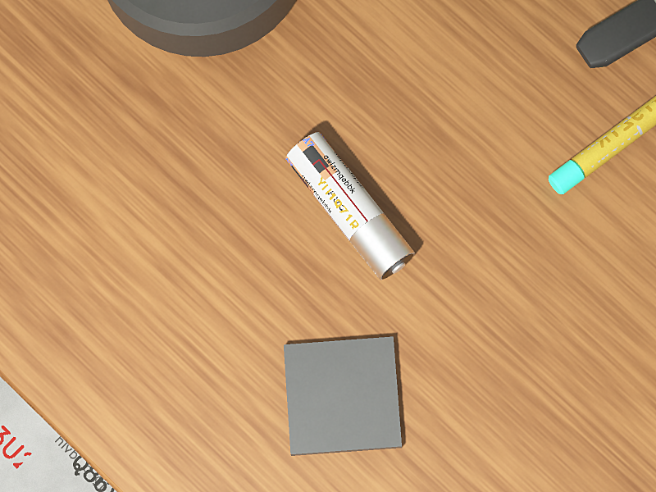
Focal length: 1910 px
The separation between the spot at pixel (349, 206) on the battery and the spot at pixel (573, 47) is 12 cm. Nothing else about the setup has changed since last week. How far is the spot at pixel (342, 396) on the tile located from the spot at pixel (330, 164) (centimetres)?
about 9.4 cm
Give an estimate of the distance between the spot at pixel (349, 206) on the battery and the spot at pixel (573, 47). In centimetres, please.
12 cm
